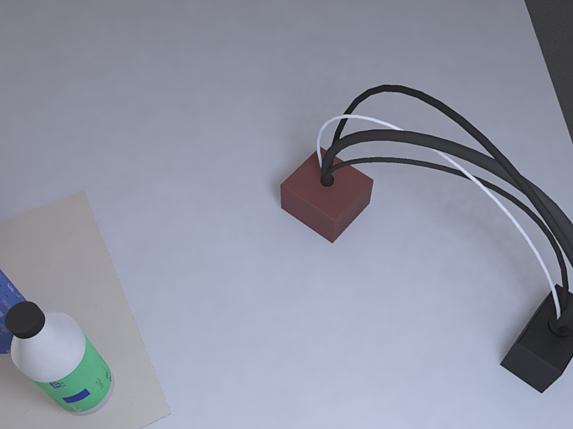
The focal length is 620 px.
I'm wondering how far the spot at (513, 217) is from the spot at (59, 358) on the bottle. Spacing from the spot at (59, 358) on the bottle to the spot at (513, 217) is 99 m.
I think there's been a mix-up: it looks like 0.453 m, not 99 m.
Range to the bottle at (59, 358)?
0.566 m.
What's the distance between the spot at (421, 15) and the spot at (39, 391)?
0.811 m.
